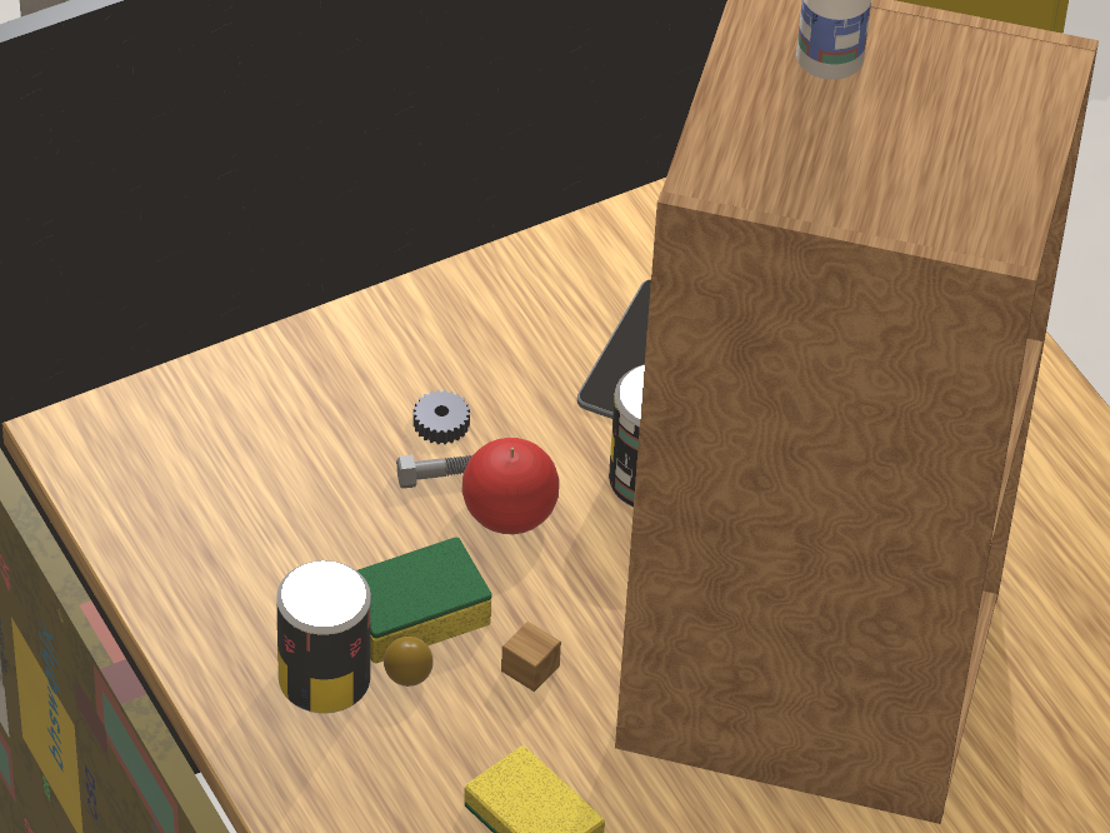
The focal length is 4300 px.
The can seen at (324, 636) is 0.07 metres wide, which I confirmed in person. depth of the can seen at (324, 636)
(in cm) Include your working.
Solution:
Real size = 7.0 cm (your figure)
Endpoints: (278, 636), (370, 636)
Size in pixels = 370 − 278 = 92 px
Depth = focal length × real size ÷ size in pixels = 4300 × 7.0 ÷ 92 = 327.2 cm
